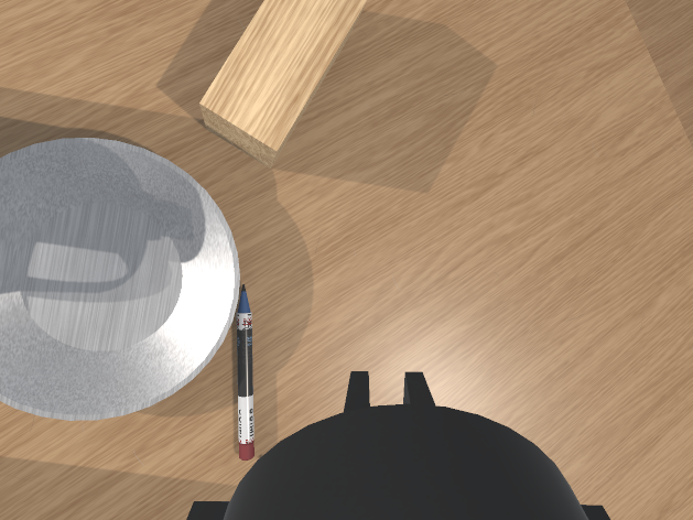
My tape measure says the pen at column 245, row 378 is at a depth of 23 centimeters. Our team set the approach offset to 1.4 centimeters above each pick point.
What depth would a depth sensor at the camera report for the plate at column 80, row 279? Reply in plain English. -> It's 21.6 centimeters away.
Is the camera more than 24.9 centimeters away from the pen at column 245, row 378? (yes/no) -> no
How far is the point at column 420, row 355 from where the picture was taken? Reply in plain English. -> 26 centimeters from the camera.
